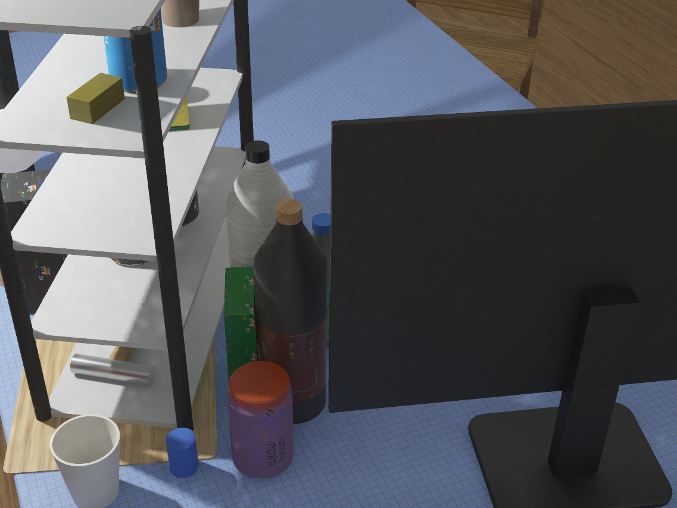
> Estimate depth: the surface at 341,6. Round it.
236 cm
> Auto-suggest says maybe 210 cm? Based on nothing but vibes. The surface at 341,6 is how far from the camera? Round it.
236 cm
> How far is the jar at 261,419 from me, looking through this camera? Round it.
114 cm
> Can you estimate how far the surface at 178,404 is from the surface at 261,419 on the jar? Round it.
14 cm
